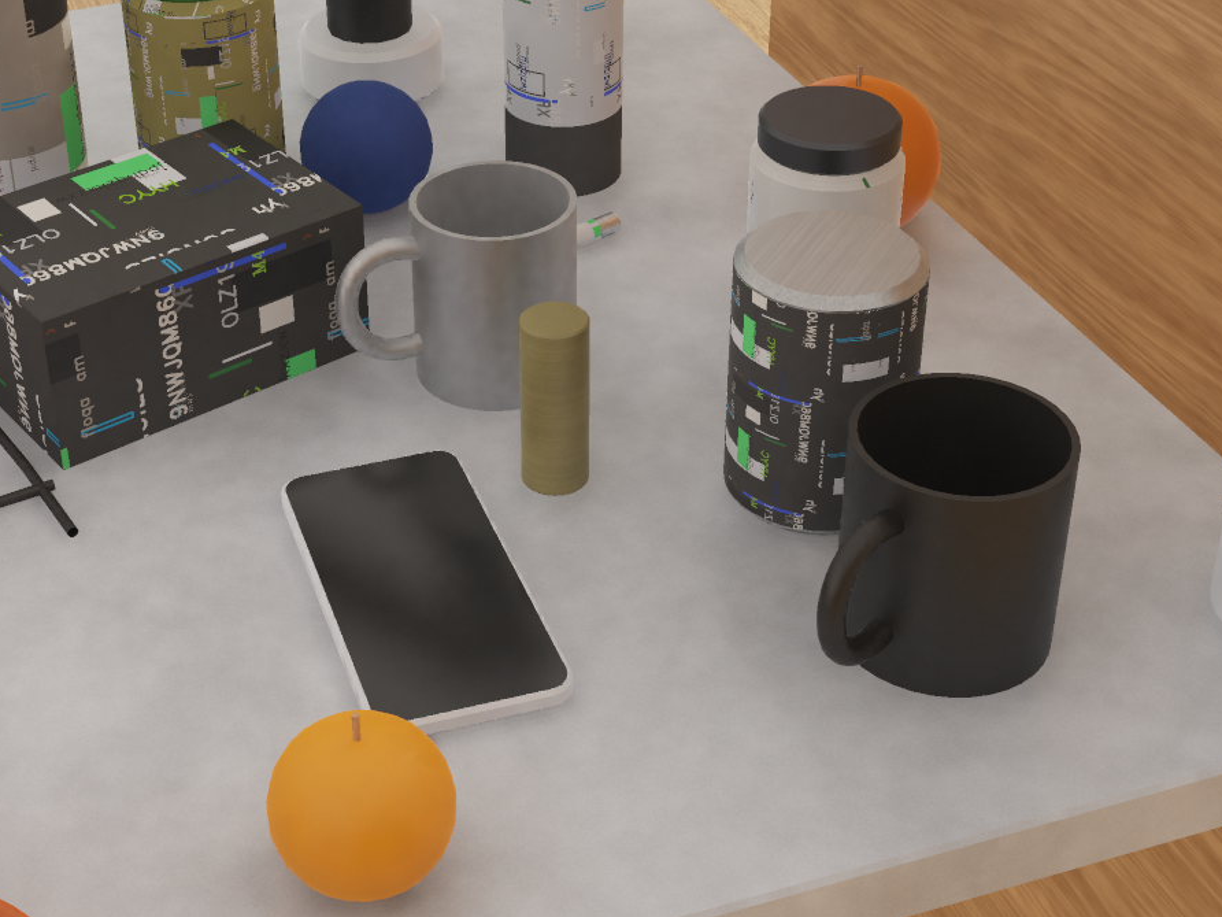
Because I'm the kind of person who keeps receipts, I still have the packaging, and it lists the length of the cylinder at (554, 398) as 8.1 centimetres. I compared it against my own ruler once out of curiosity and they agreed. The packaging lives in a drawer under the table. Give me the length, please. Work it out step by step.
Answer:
Physical size = 8.1 cm (given)
Answer: 8.1 cm
